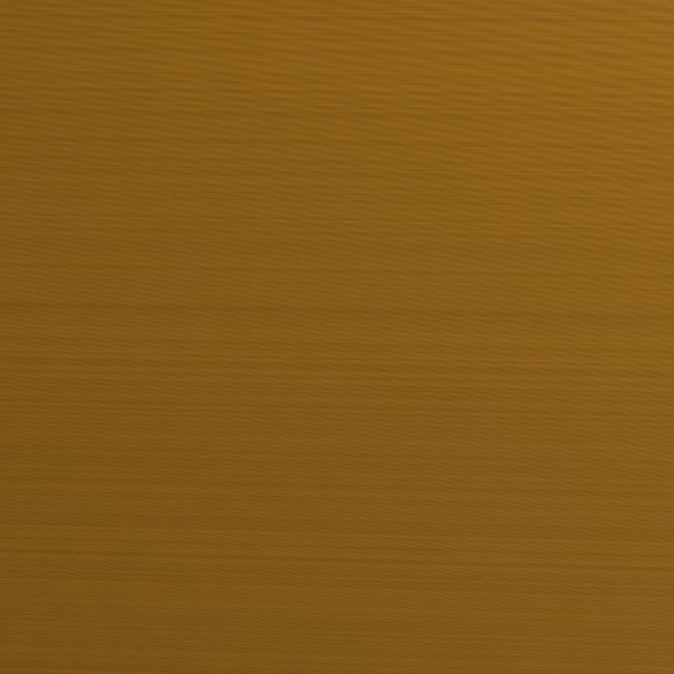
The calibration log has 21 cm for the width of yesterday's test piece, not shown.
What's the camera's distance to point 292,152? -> 139 cm.
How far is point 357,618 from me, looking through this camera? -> 143 cm.
